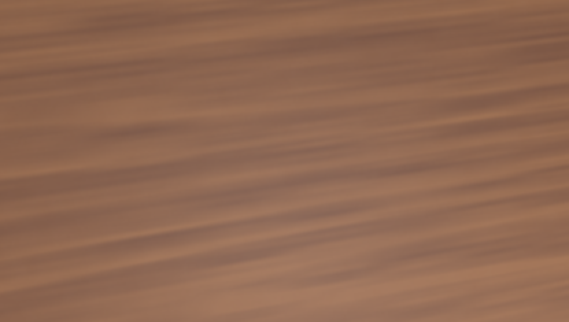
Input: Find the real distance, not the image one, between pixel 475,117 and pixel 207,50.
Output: About 10.1 centimetres apart.
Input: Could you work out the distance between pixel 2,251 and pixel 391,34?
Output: 15.2 centimetres
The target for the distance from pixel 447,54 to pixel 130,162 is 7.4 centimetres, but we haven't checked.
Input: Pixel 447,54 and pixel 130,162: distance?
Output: Around 12 centimetres.
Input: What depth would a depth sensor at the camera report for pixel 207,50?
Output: The camera is 19.3 centimetres from pixel 207,50.
